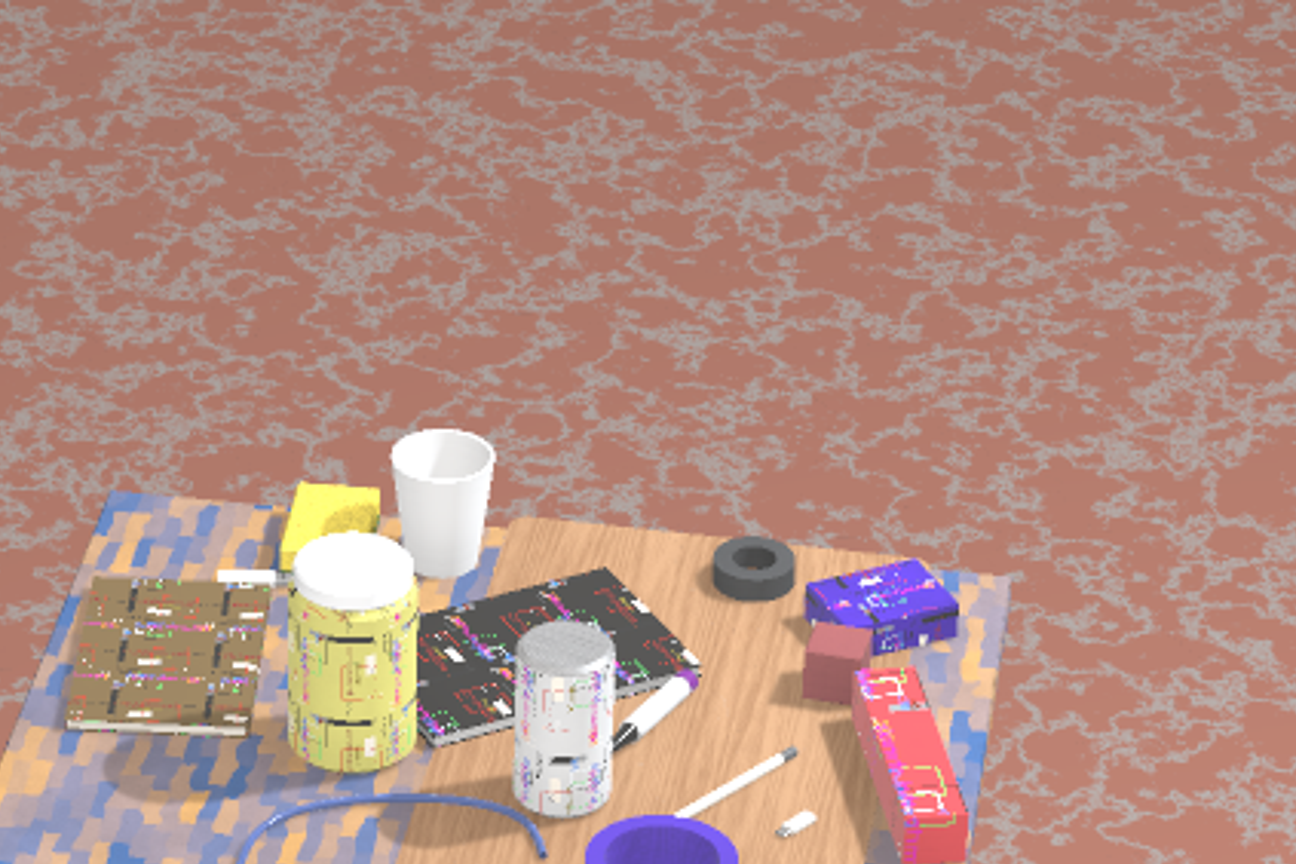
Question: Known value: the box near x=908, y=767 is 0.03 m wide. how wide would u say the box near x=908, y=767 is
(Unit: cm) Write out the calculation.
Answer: Real span = 3.0 cm, as given
No estimate is needed, so the answer is 3.0 cm.
